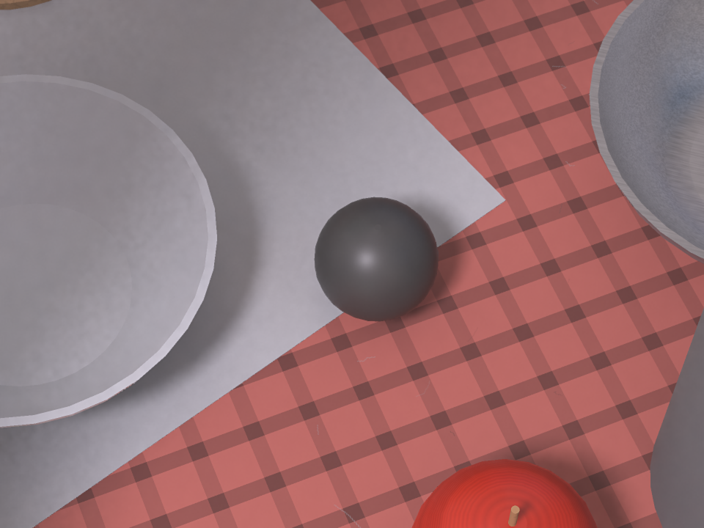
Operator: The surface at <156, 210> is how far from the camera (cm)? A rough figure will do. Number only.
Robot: 65
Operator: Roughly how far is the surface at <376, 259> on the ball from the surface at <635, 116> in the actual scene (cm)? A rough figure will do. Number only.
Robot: 12
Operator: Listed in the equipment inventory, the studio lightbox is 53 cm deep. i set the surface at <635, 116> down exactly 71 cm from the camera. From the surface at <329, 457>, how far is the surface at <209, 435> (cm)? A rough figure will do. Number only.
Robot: 4
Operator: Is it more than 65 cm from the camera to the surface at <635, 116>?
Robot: yes
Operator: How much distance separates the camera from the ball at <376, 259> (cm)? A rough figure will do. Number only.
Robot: 65
